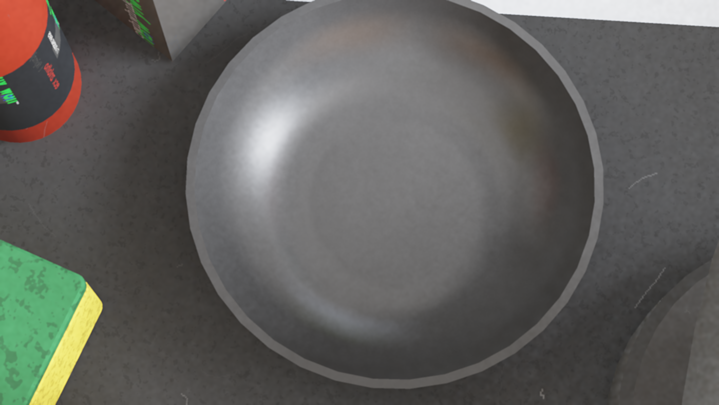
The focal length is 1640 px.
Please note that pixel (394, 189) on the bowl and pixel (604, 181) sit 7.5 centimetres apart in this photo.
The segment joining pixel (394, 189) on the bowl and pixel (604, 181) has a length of 7.5 centimetres.
